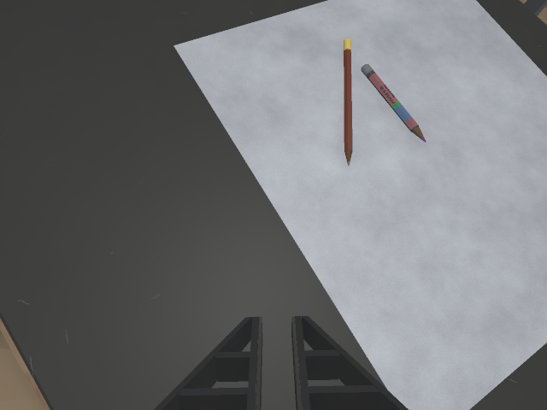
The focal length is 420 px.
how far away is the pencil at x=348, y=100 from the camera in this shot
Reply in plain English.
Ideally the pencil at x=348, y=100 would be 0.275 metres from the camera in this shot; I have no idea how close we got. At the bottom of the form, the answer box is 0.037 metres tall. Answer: The pencil at x=348, y=100 sits about 0.354 metres away.
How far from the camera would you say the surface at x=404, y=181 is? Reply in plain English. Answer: Roughly 0.339 metres.
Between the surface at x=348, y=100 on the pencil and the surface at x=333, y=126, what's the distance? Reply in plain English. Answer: 0.028 metres
